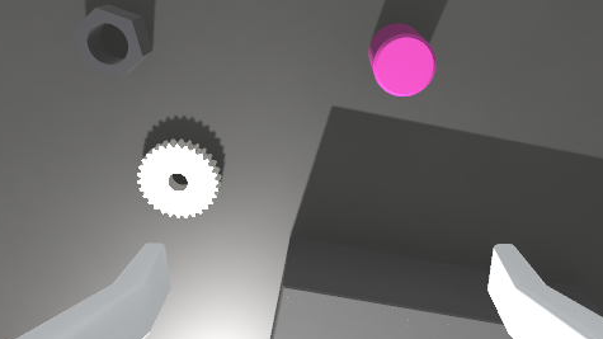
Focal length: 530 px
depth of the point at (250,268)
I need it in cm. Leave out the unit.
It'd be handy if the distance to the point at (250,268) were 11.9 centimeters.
28.2
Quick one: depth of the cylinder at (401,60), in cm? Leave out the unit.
20.5
